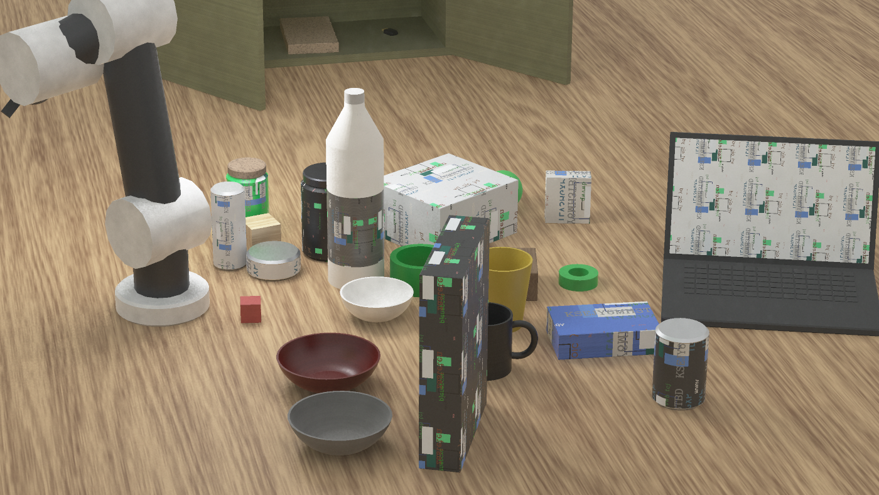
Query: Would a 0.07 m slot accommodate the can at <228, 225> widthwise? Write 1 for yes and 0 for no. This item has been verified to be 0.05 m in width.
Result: 1
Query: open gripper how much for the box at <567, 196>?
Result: 0.07 m.
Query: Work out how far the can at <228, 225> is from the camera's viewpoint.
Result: 3.22 m.
